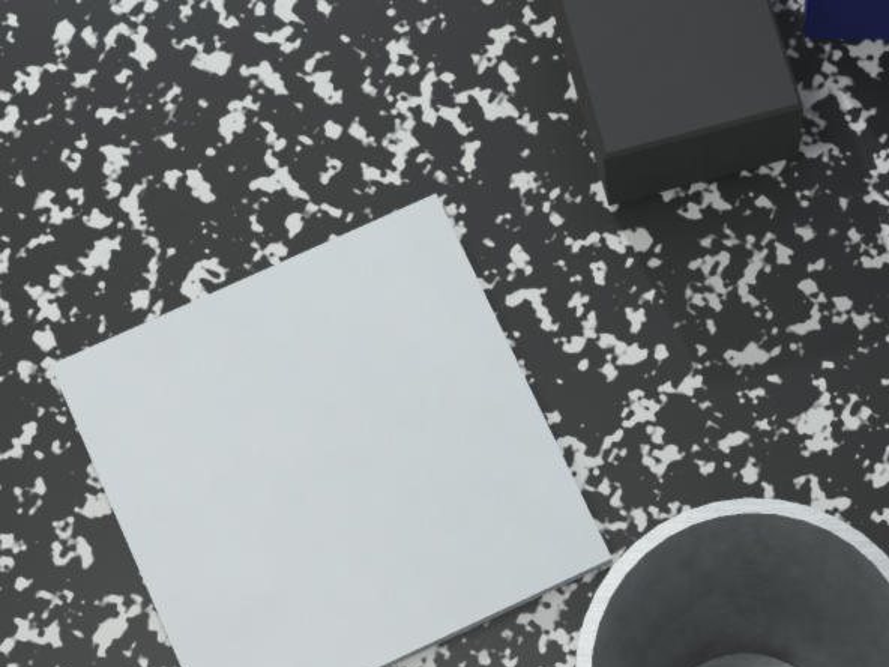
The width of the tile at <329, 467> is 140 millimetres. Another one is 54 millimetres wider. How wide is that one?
That comes to 194 millimetres.

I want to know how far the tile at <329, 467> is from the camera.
In camera coordinates, the tile at <329, 467> has a depth of 782 millimetres.

